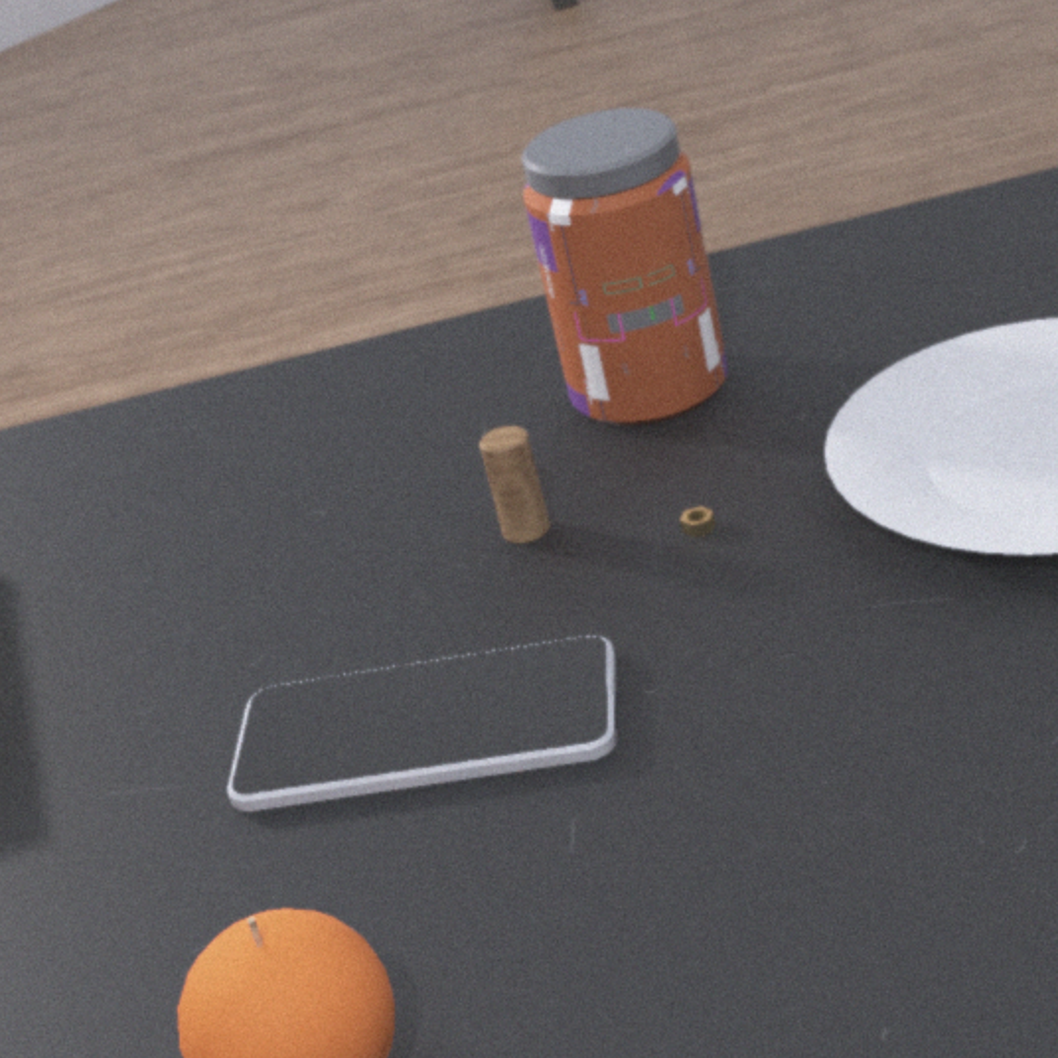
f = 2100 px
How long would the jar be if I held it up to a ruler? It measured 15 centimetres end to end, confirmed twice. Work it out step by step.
True size ≈ 15.0 cm, as given
So the length is 15.0 cm.
